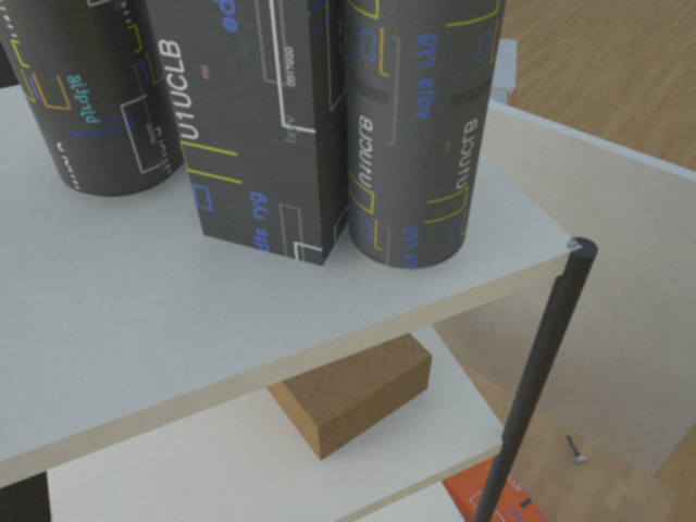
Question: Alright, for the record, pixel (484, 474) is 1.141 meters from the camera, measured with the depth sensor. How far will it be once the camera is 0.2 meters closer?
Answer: 0.941 meters

